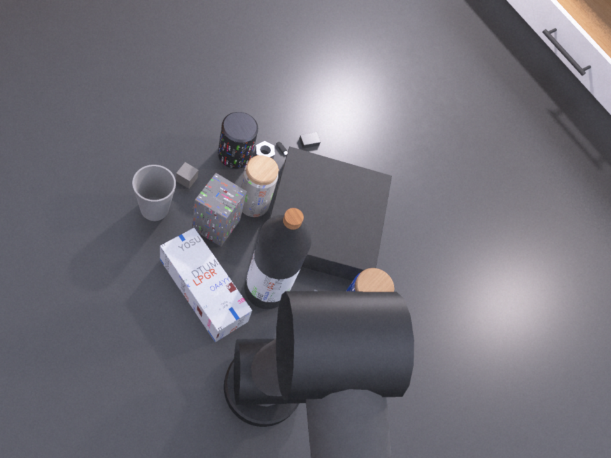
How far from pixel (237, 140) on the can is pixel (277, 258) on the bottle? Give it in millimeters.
339 mm

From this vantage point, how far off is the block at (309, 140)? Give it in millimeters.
1492 mm

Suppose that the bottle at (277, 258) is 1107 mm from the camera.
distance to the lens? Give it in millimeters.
1107 mm

